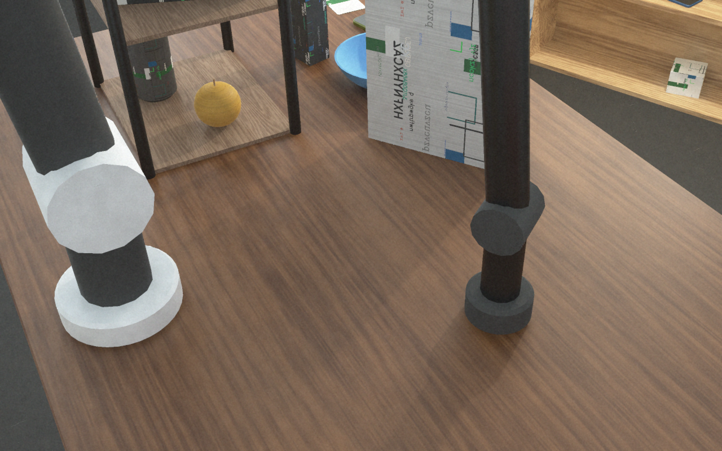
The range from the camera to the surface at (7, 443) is 1784 mm.
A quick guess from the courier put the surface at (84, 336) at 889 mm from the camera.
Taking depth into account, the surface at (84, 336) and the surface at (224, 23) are 621 mm apart.
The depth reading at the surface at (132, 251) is 873 mm.
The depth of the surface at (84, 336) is 893 mm.
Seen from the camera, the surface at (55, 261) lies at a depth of 1006 mm.
